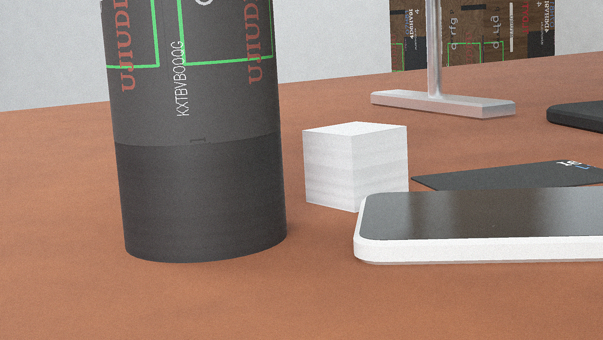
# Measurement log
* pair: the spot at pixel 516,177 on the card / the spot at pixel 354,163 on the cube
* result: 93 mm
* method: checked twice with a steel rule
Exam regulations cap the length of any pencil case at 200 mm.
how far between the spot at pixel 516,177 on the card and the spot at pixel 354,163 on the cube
93 mm
